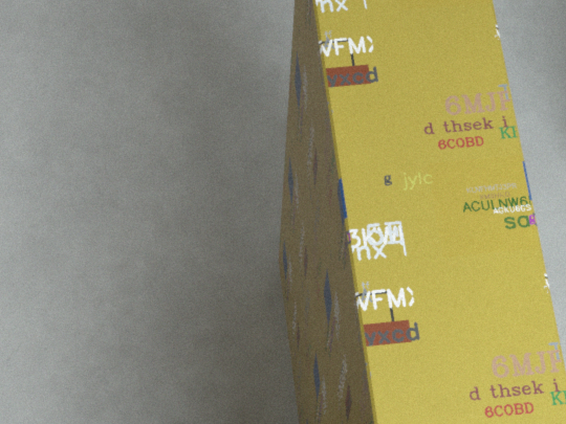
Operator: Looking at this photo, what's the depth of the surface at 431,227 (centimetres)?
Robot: ~46.5 cm
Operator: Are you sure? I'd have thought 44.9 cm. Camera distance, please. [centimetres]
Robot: ~46.5 cm
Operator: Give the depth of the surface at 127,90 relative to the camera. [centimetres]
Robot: ~79.5 cm
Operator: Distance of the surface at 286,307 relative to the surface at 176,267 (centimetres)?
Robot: ~5.7 cm
